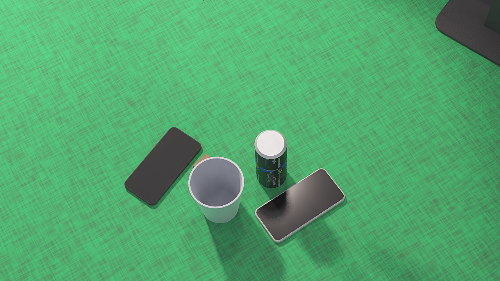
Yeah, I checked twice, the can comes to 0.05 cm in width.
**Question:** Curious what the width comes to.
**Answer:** Roughly 0.05 m. The 0.05 cm figure must have the wrong number or unit.

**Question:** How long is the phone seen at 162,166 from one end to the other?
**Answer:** About 0.14 m

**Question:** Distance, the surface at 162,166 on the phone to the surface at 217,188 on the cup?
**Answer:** About 0.11 m

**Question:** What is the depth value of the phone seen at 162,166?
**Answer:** About 1.62 m

